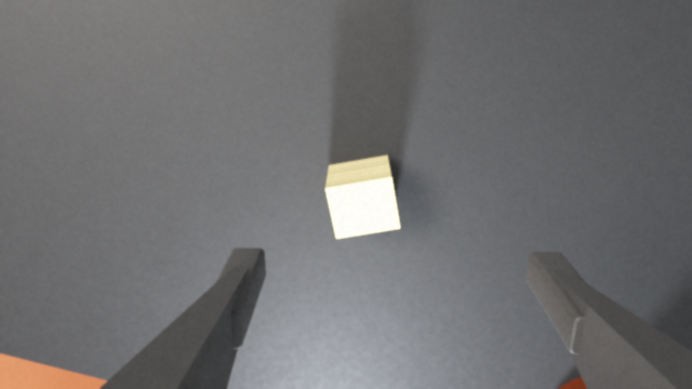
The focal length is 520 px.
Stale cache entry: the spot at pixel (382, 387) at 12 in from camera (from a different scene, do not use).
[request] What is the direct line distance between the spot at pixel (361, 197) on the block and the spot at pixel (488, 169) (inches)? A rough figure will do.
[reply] About 4 in, straight-line.
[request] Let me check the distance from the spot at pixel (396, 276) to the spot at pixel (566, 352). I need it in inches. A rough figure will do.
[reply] Just about 6 in.
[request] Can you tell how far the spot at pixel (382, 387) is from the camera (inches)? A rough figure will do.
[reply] Its depth is about 16 in.
